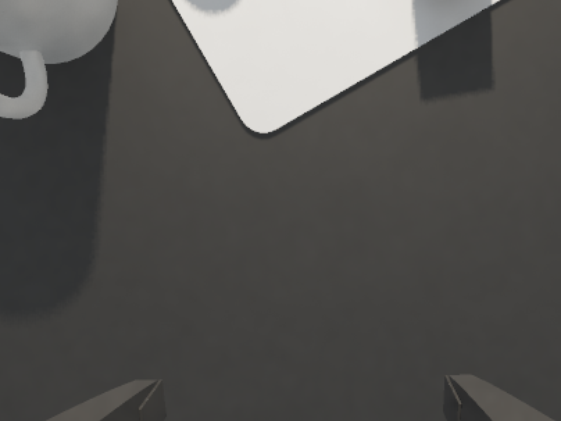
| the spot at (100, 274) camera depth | 0.3 meters |
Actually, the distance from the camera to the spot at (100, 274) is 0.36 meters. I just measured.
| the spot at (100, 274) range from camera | 0.36 meters |
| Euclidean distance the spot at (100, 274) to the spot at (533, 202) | 0.34 meters |
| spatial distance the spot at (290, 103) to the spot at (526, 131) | 0.18 meters |
